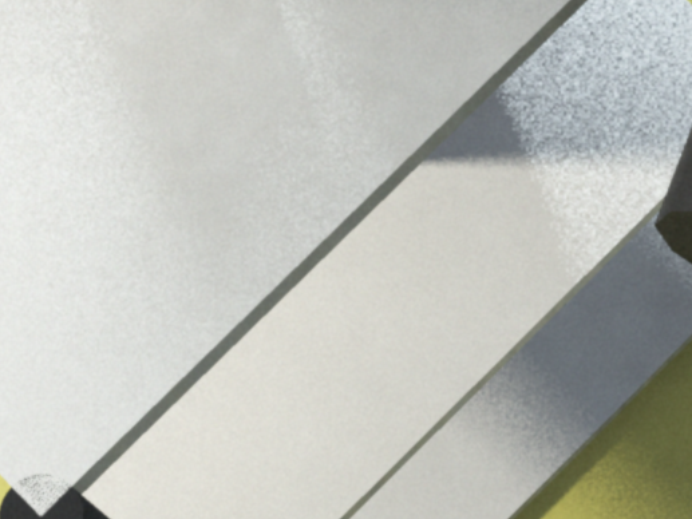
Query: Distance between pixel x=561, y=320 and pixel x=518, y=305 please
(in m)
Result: 0.307 meters.
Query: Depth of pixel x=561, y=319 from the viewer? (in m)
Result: 1.374 meters.
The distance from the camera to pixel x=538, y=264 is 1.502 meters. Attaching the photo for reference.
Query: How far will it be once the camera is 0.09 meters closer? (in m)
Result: 1.412 meters.
